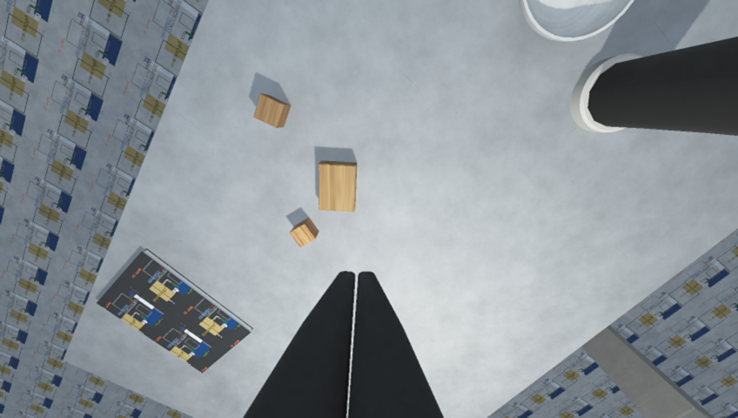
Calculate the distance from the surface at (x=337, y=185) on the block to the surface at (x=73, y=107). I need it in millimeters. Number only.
1535
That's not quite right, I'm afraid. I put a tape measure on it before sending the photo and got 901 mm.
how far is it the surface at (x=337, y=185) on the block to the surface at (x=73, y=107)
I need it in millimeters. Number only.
901
